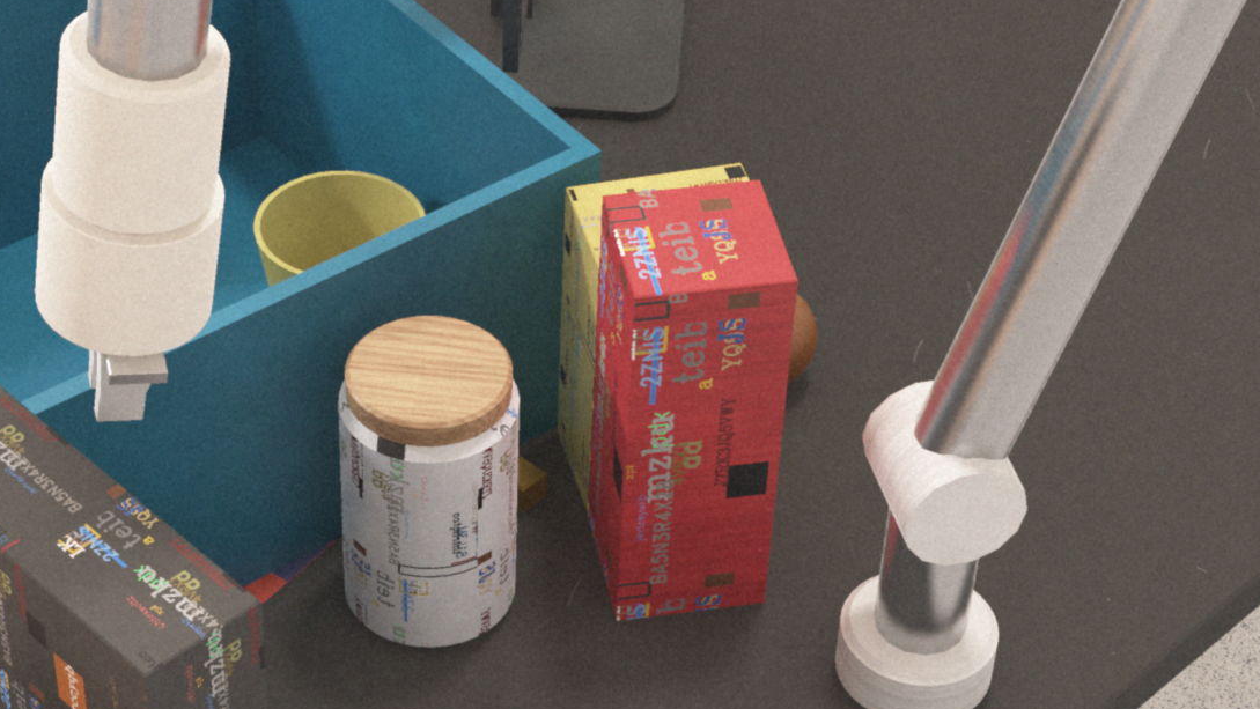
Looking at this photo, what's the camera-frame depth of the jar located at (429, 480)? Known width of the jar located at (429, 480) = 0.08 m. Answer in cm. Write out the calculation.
Physical size ≈ 8.0 cm, as given
Opposite edges: (341, 481), (516, 481)
Apparent size = 516 - 341 = 175 px
Focal length ≈ 2990 px
Distance = focal length * physical size / apparent size = 2990 * 8.0 / 175 = 136.7 cm
